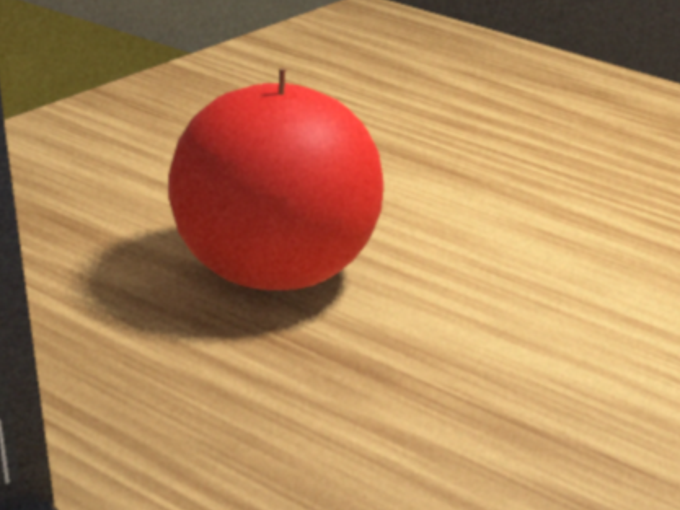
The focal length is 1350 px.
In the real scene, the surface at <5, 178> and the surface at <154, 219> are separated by 8.4 inches, point to point.
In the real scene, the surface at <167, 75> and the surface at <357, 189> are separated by 10.3 inches, point to point.
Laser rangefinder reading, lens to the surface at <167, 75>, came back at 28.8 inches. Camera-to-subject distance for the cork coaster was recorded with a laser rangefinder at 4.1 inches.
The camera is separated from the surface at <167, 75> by 28.8 inches.
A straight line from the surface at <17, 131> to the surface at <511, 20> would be 12.8 inches long.
